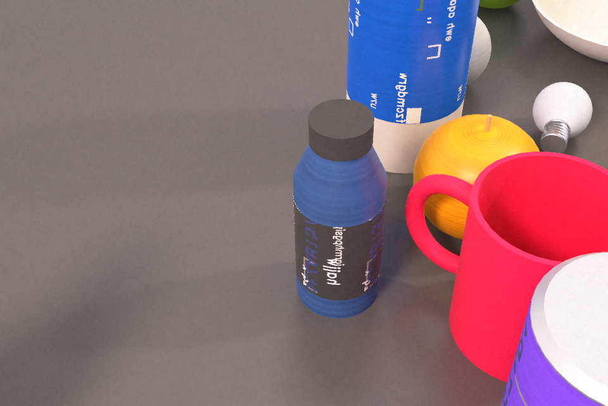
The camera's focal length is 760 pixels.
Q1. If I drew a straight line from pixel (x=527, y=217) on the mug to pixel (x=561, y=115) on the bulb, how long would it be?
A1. About 4.8 inches.

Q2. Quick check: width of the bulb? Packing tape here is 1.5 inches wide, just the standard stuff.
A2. I'd put it at 1.4 inches.

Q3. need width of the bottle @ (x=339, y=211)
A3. Maybe 1.7 inches.

